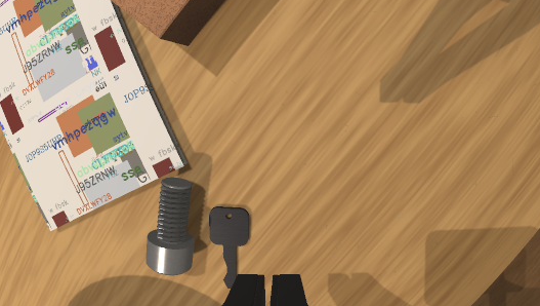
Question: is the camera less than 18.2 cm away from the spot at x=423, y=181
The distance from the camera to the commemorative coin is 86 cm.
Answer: No.

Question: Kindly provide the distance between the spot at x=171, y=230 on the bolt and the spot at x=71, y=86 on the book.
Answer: About 11.5 cm.

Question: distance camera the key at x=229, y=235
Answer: About 25.8 cm.

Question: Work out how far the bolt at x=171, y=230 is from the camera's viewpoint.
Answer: About 23.9 cm.

